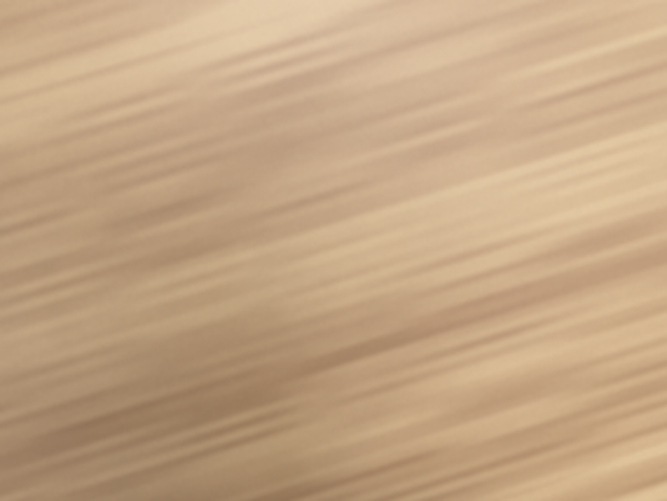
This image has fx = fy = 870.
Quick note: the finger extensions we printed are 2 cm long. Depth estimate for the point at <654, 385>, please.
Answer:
Approximately 17.1 cm
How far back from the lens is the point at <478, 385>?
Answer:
Approximately 16.8 cm
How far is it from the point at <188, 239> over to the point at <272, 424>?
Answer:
Approximately 3.9 cm
